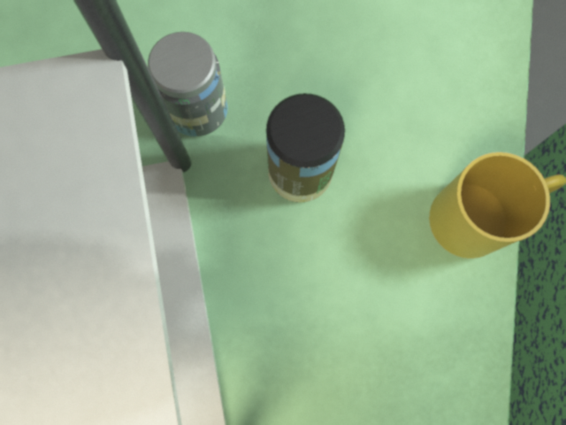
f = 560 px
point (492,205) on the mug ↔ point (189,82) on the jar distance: 32.3 centimetres.
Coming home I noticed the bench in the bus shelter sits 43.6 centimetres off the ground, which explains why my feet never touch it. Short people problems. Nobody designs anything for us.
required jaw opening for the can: 6.1 centimetres.
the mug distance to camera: 57.3 centimetres.
